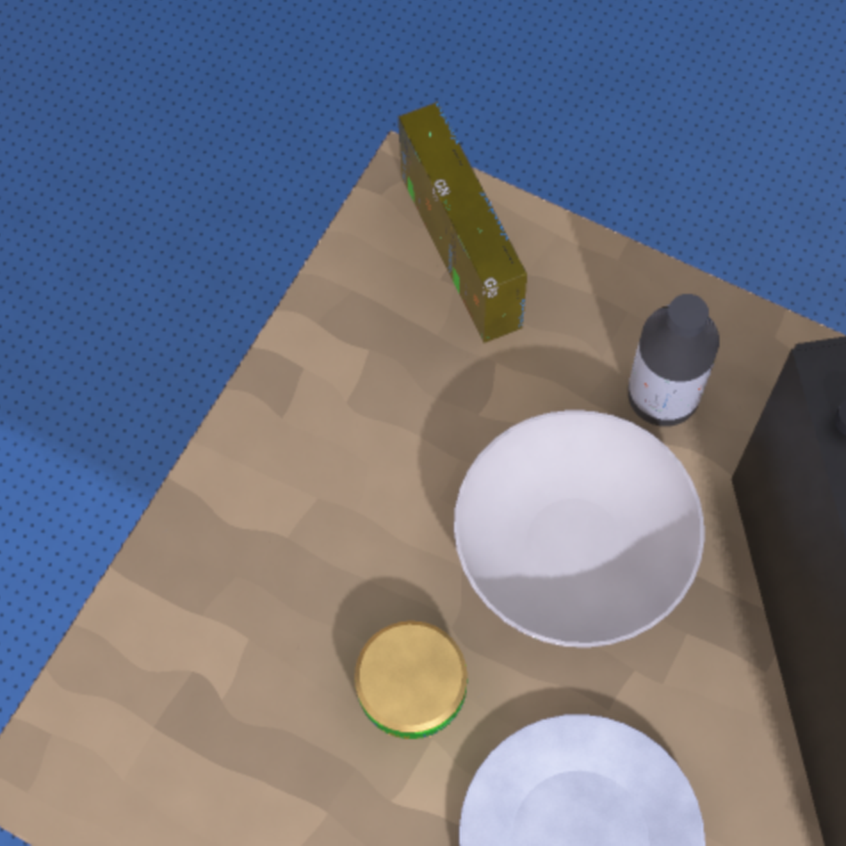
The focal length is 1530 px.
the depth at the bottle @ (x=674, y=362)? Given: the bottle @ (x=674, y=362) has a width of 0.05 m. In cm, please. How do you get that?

Actual size = 5.0 cm (given)
Edges: (638, 347), (709, 371)
Size in the image = √((709 - 638)² + (371 - 347)²) = 75 px
Depth = focal length · actual size / size in the image = 1530 · 5.0 / 75 = 102.0 cm
